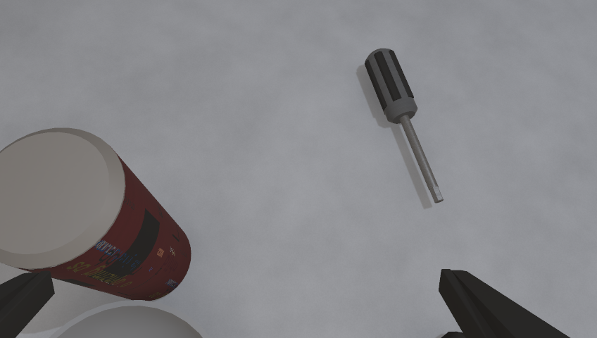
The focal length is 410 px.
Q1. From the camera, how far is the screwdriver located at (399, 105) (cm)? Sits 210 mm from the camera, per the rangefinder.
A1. 21 cm

